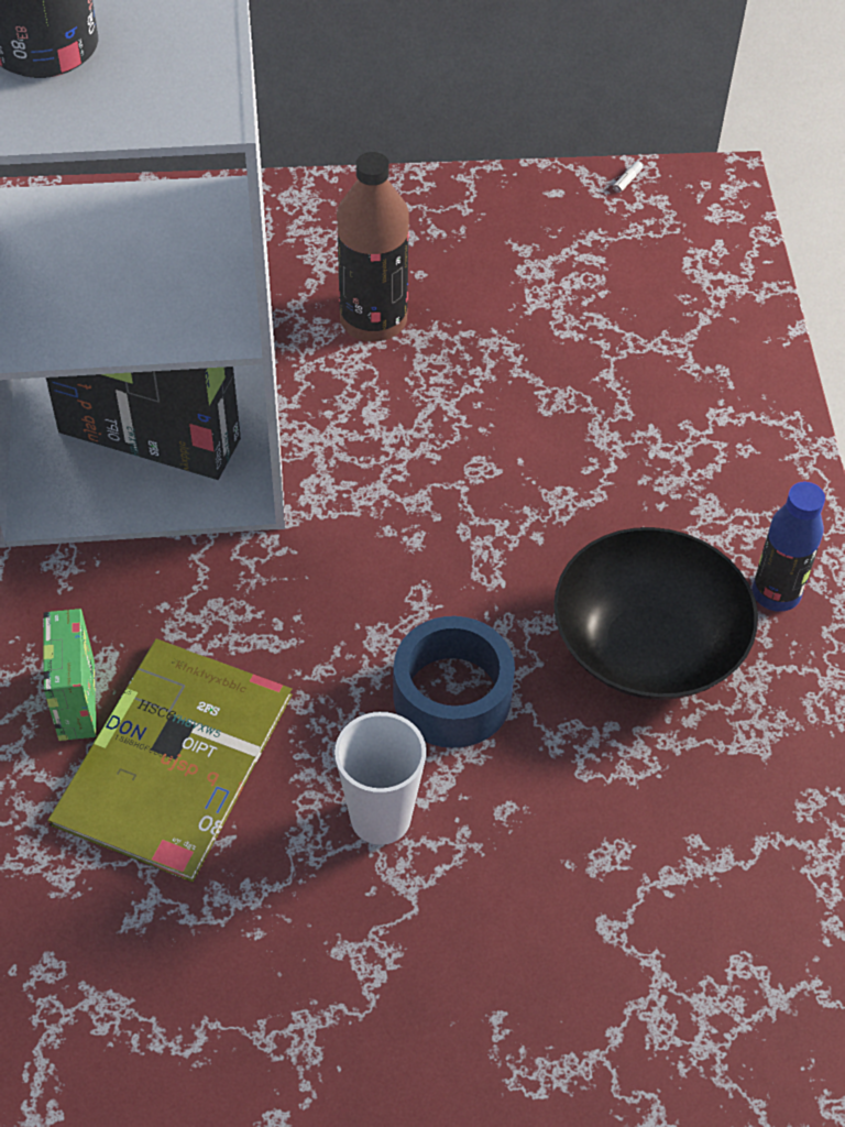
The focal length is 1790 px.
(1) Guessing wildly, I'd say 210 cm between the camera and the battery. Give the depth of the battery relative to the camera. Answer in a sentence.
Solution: The range from the camera to the battery is 188 cm.
